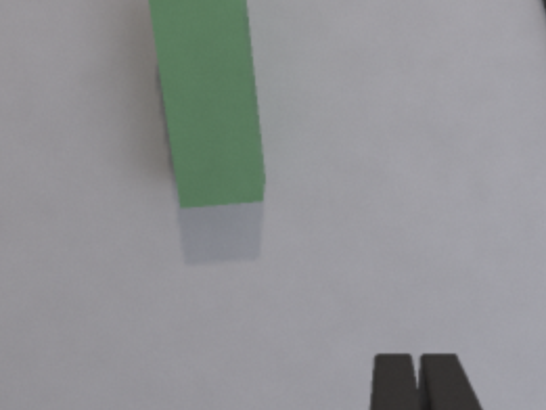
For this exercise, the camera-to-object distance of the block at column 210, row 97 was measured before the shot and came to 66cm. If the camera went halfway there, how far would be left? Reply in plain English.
It works out to 33cm.
